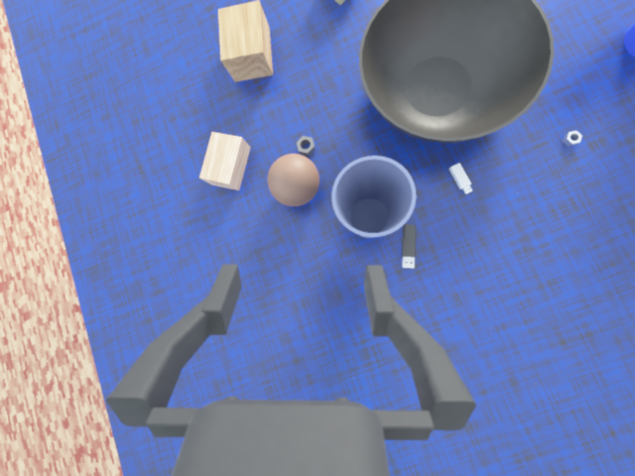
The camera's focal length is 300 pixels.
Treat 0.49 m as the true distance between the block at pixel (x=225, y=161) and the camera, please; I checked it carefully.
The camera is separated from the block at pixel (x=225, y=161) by 0.49 m.
